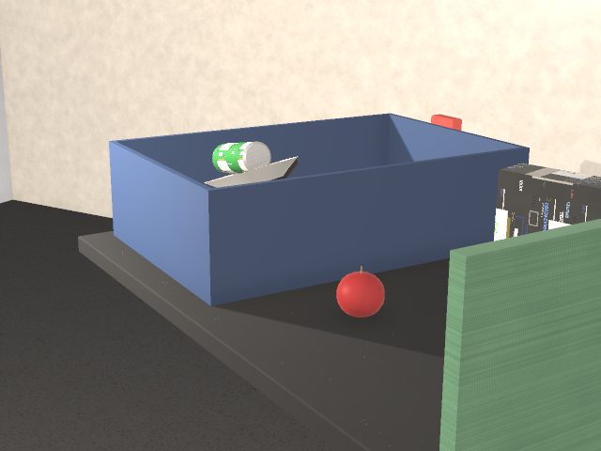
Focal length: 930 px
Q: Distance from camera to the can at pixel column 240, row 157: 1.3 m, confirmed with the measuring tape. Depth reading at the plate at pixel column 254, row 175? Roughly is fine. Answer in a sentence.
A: The scene depth at the plate at pixel column 254, row 175 is 1.3 m.
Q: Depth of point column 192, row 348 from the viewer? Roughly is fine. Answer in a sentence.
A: The camera is separated from point column 192, row 348 by 2.9 m.
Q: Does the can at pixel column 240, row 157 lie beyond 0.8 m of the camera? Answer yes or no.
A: yes
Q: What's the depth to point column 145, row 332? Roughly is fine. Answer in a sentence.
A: The depth of point column 145, row 332 is 3 m.
